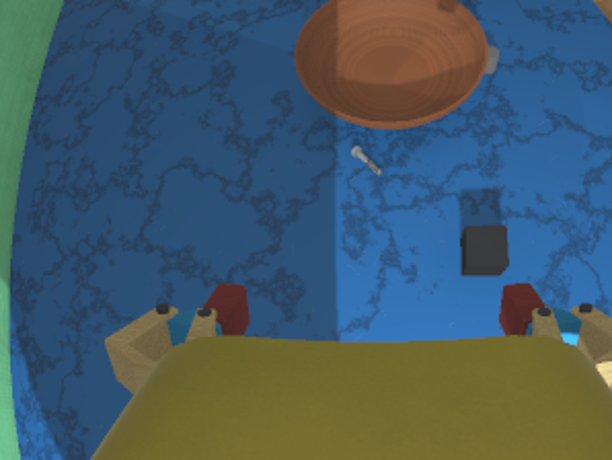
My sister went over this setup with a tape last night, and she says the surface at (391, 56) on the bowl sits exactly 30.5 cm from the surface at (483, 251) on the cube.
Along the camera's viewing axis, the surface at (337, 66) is 55.5 cm out.
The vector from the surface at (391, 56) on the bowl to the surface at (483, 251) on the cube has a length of 30.5 cm.
